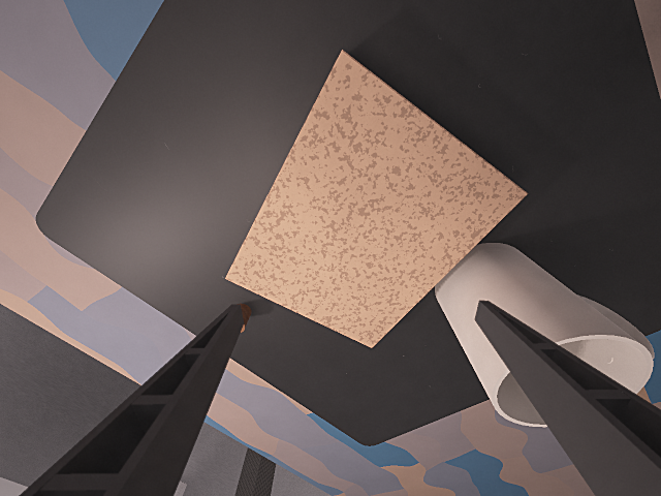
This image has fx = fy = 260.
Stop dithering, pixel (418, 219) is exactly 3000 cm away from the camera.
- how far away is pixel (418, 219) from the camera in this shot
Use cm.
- It looks closer to 19.3 cm, so I'd double-check that 3000 cm.
